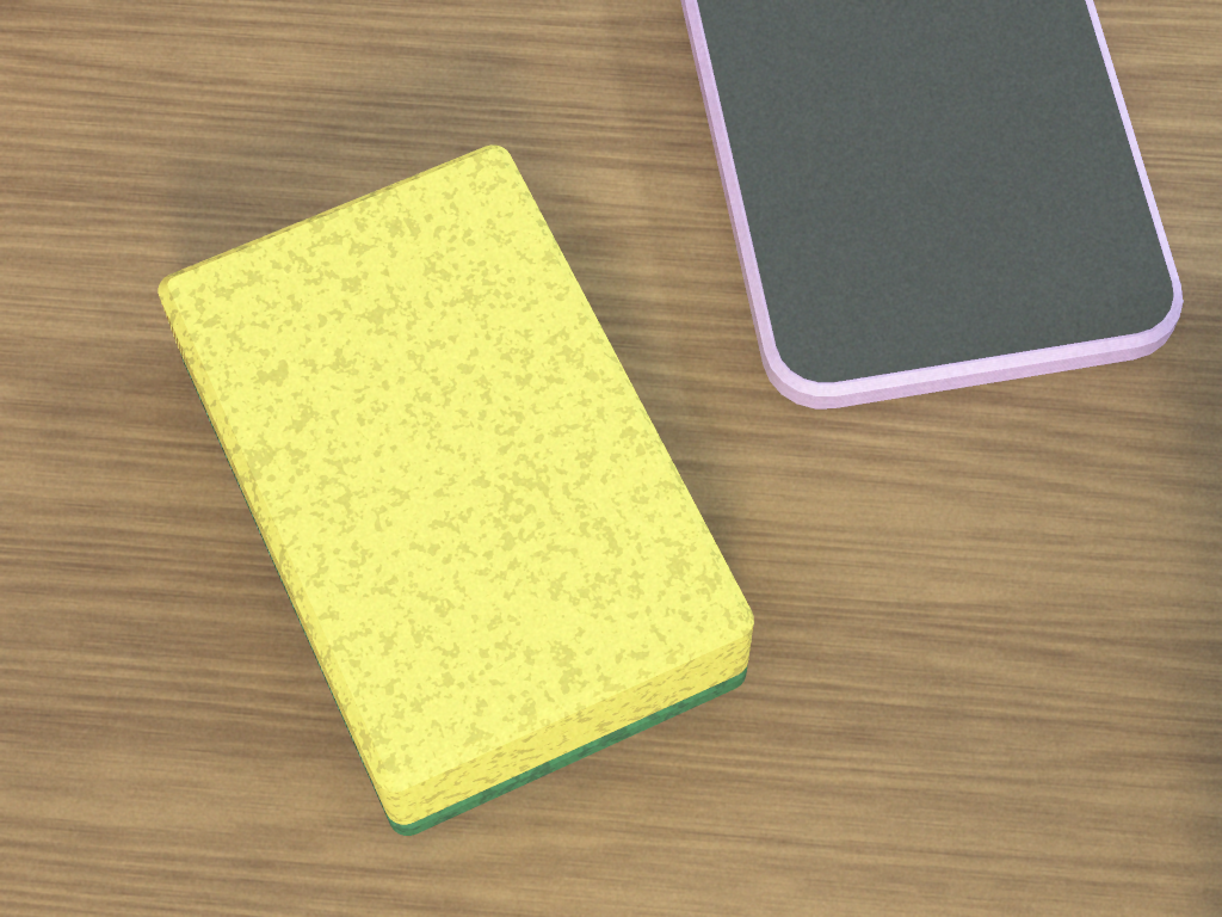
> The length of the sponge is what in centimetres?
10 centimetres
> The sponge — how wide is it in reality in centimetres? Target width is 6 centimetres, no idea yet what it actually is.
7 centimetres
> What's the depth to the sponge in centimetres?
40 centimetres
